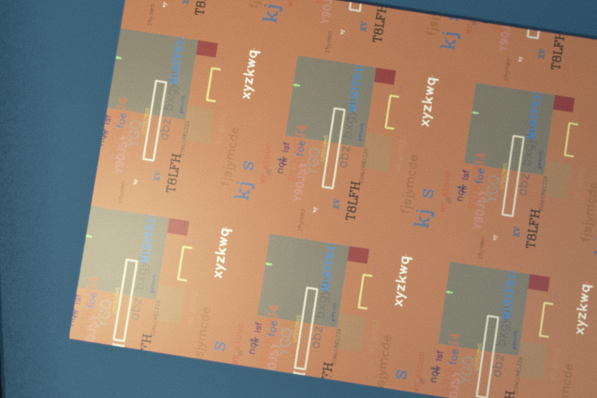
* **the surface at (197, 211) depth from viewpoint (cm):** 38
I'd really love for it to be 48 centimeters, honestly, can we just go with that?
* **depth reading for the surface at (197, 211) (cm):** 38
